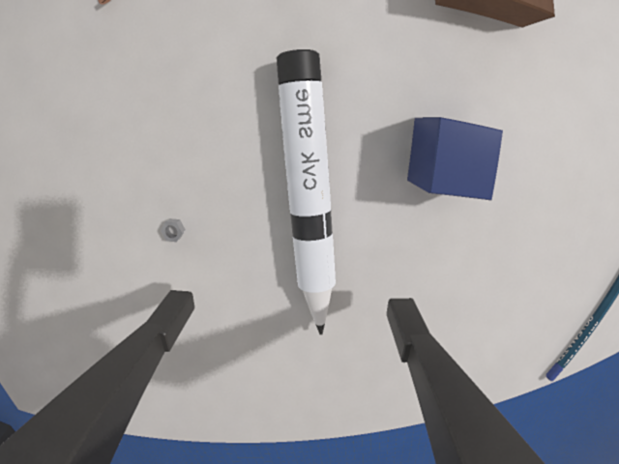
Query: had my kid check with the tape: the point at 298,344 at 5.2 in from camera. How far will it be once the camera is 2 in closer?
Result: 3.2 in.
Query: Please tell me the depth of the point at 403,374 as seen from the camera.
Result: About 5.5 in.
